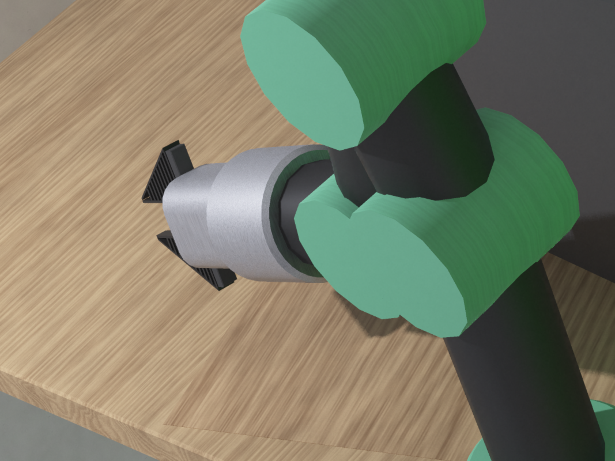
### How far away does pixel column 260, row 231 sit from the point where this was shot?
1056 millimeters

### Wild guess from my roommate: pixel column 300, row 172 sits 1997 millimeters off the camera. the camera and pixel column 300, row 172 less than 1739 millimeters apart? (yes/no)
yes

